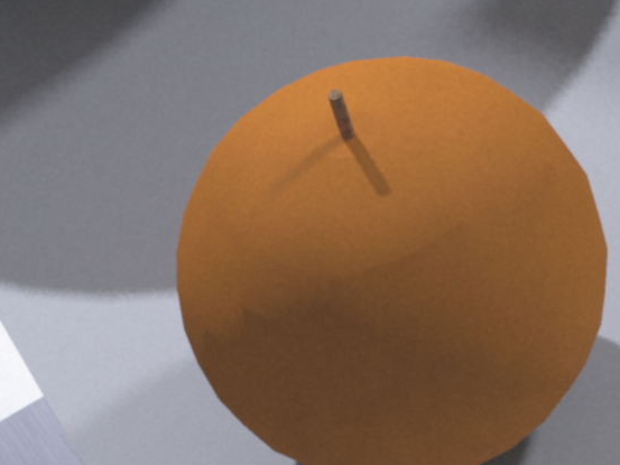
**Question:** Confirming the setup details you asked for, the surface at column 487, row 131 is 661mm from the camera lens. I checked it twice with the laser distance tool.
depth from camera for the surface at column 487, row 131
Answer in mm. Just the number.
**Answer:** 661

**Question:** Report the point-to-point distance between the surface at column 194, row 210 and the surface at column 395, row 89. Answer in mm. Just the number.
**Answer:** 46

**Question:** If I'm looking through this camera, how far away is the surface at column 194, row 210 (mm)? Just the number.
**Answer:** 675

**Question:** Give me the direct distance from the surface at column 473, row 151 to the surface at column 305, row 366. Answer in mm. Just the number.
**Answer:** 52

